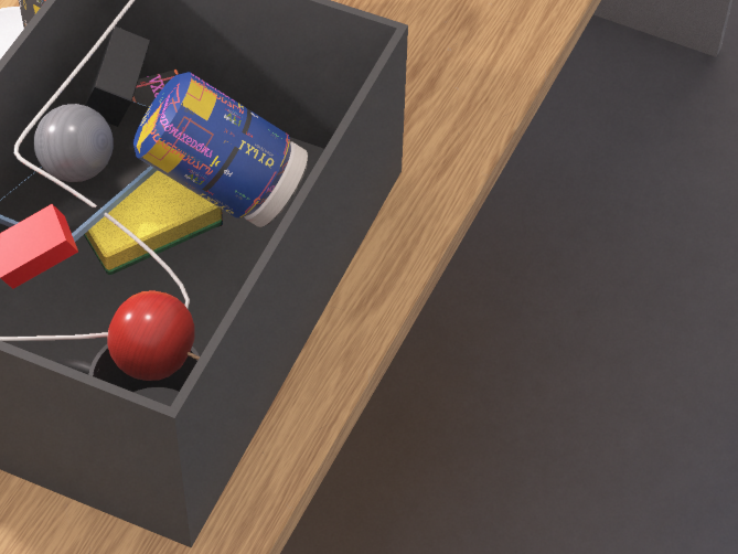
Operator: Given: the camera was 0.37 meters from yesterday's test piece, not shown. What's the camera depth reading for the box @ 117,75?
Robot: Estimated at 1.36 meters.
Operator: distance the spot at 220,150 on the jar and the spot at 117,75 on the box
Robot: It comes to 0.13 meters.
